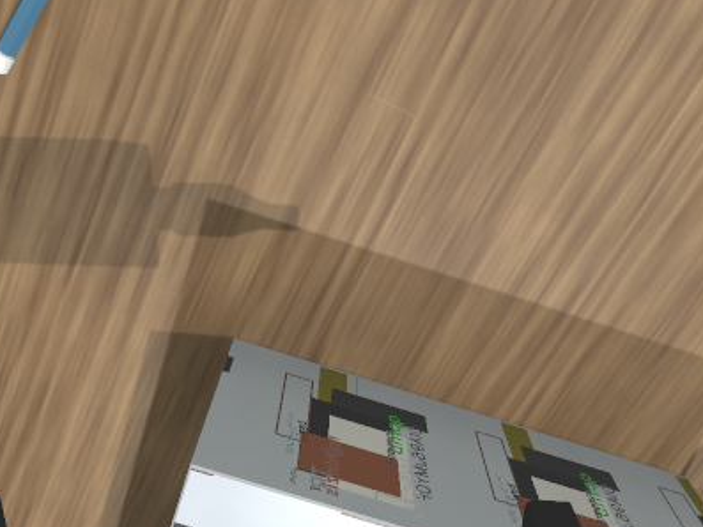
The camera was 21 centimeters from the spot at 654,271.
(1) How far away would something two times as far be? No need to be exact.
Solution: 42 centimeters
